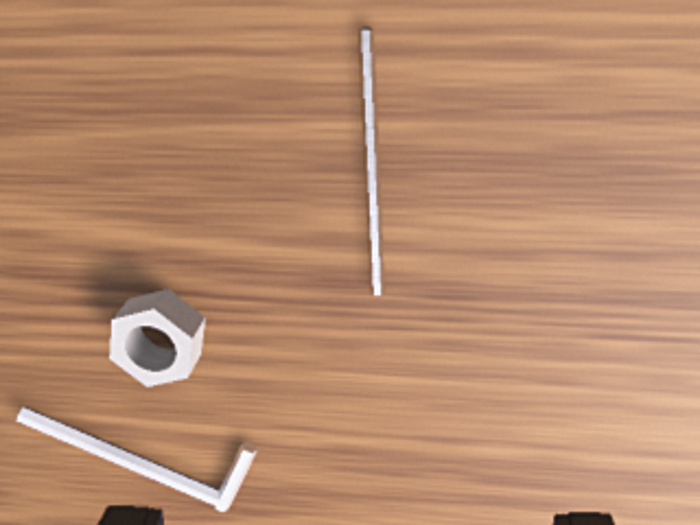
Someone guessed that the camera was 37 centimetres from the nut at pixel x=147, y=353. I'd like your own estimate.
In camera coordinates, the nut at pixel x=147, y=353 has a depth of 27 centimetres.
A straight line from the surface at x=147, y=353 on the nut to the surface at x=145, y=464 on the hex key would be 5 centimetres long.
